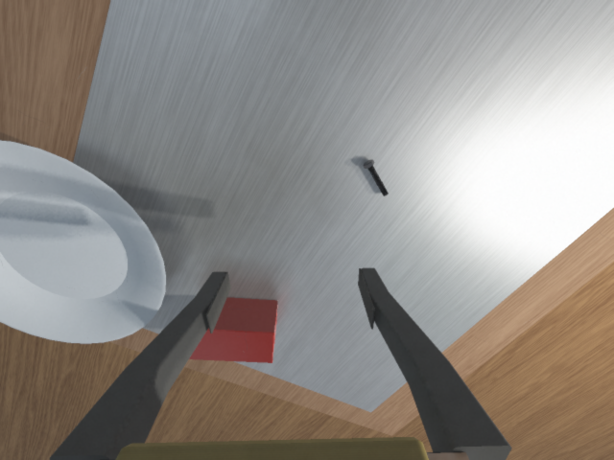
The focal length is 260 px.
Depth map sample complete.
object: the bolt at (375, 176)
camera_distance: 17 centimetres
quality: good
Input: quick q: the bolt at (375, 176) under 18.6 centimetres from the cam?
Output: yes
